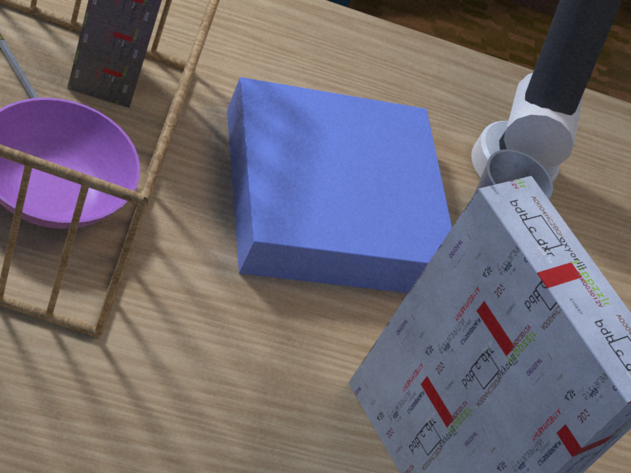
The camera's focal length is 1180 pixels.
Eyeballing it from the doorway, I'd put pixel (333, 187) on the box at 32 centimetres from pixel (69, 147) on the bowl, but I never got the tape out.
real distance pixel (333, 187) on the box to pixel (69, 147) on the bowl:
27.5 centimetres.
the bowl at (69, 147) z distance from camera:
120.4 centimetres.
